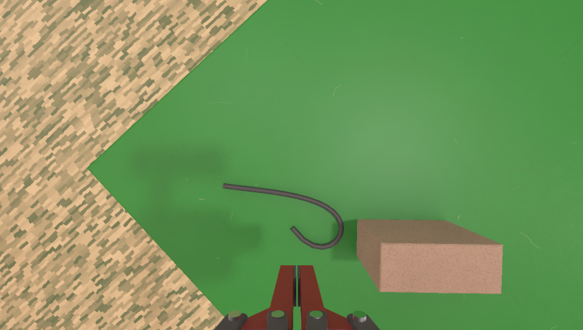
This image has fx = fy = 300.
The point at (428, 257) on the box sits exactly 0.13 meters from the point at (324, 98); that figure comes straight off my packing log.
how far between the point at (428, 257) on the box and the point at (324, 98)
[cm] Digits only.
13
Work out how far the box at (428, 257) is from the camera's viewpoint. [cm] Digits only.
16.9
